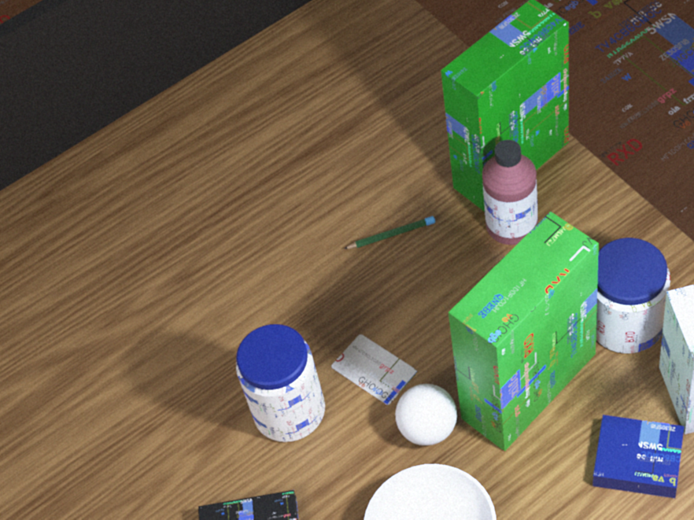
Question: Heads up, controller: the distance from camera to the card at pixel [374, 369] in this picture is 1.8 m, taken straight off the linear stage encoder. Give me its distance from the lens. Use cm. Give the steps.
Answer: Distance ≈ 180.0 cm (from the question)
There's nothing to calculate: the depth is 180.0 cm.
